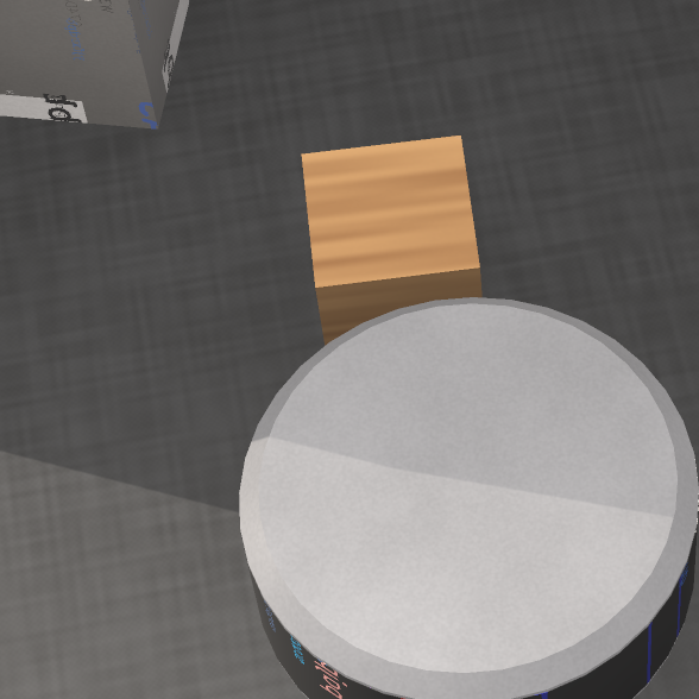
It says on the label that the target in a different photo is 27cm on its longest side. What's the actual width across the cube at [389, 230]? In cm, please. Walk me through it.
Distance: about 53.7 cm
Opposite edges: (312, 249), (473, 226)
Span in pixels = sqrt((473 - 312)^2 + (249 - 226)^2) = 163 px
Focal length: about 2740 px
Real span = distance * span in pixels / focal length = 53.7 * 163 / 2740 = 3.2 cm
